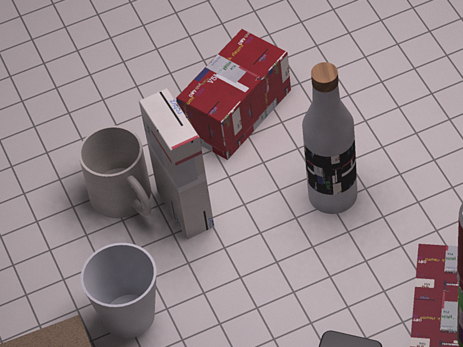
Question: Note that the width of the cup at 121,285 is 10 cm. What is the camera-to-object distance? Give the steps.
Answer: Physical span ≈ 10.0 cm (as stated)
Opposite edges: (84, 290), (155, 290)
Span in pixels = 155 - 84 = 71 px
Focal length ≈ 1700 px
Depth = focal length × physical span / span in pixels = 1700 × 10.0 / 71 = 239.4 cm
